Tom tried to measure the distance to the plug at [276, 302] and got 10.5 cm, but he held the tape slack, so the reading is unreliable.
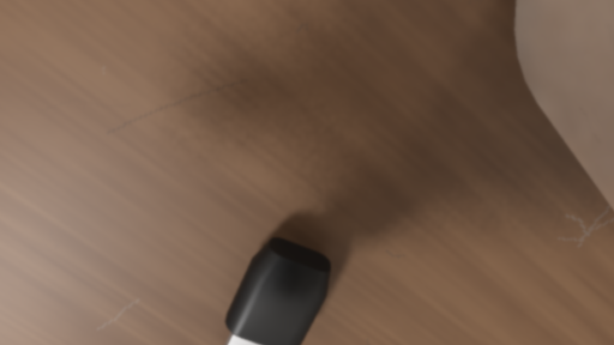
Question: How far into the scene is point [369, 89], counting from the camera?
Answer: Seen from the camera, point [369, 89] lies at a depth of 11.1 cm.

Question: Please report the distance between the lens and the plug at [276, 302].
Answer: The plug at [276, 302] is at a depth of 11.7 cm.

